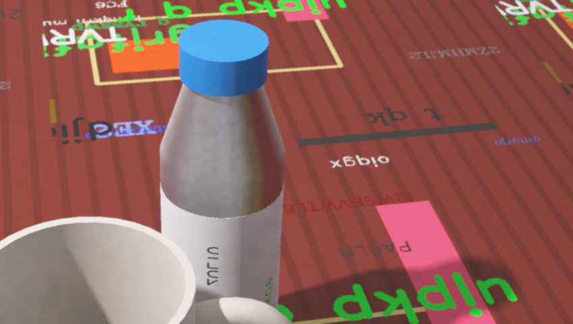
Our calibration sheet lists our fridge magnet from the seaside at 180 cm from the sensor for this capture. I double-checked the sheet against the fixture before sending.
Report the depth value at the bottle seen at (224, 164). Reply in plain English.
It's about 38.4 cm away.
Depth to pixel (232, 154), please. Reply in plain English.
38.3 cm, roughly.
